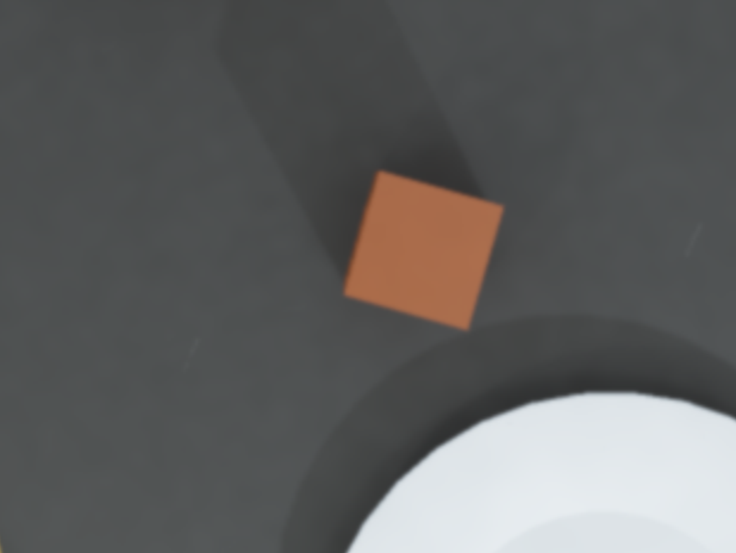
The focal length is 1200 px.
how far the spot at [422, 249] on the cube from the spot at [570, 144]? 77 millimeters
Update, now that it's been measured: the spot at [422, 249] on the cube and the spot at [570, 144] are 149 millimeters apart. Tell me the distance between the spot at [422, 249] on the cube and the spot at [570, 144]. 149 millimeters
